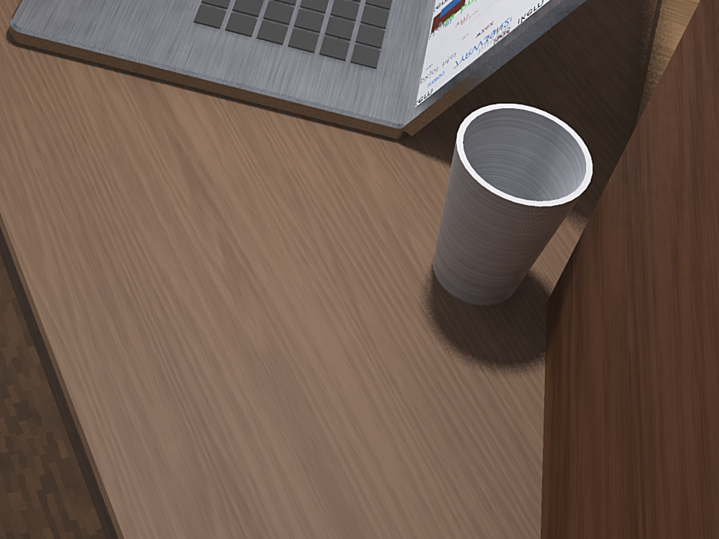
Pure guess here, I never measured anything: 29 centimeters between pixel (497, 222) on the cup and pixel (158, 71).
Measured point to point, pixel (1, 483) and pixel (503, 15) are 104.2 centimeters apart.
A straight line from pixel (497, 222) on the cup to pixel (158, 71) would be 23.1 centimeters long.
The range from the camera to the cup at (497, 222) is 59.1 centimeters.
